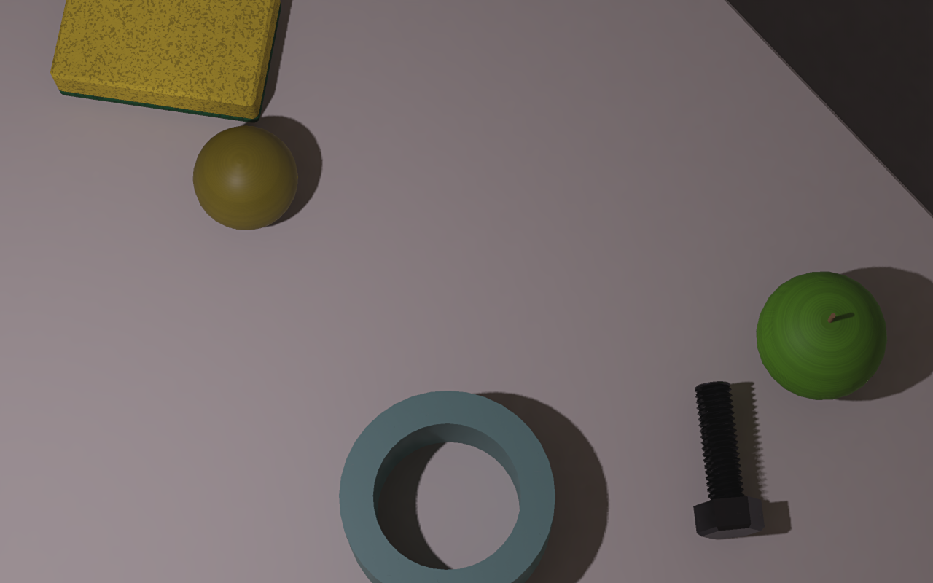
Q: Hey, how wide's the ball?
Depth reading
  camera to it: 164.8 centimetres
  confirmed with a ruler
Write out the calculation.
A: Depth = 164.8 cm, as given
Endpoints: (199, 153), (291, 202)
Size in the image = sqrt((291 - 199)**2 + (202 - 153)**2) = 104 px
Focal length ~ 2220 px
Real size = depth * size in the image / focal length = 164.8 * 104 / 2220 = 7.7 cm
